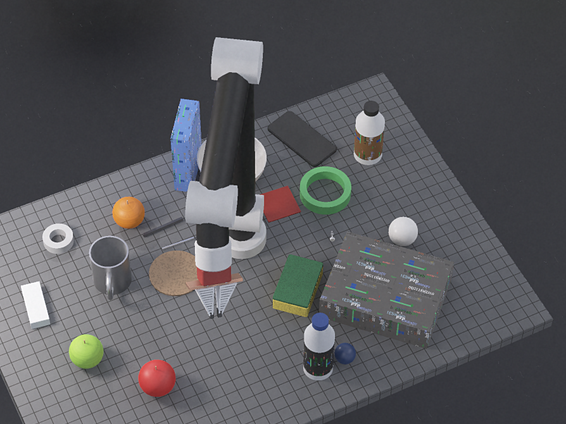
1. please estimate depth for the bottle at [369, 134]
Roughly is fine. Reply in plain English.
Approximately 3.3 meters.
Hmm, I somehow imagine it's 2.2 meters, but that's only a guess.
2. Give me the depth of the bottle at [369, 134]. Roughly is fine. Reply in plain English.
About 3.3 meters.
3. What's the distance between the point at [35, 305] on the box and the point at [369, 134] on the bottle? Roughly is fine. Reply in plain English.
My estimate is 0.7 meters.
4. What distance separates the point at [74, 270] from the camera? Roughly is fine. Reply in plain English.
Maybe 3.2 meters.
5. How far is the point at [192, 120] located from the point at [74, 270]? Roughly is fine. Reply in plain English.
roughly 0.4 meters
